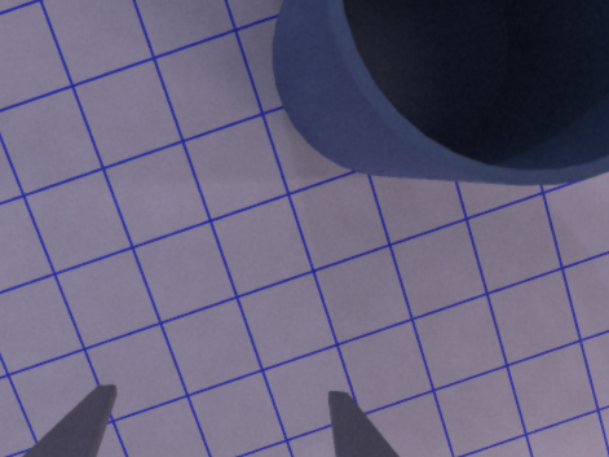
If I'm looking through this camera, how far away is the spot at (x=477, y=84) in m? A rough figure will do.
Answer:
0.22
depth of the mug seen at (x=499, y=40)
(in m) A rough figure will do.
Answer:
0.22
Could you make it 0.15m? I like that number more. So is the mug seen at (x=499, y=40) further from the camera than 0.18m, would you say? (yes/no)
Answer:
yes
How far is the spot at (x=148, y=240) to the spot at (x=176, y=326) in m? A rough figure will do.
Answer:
0.03
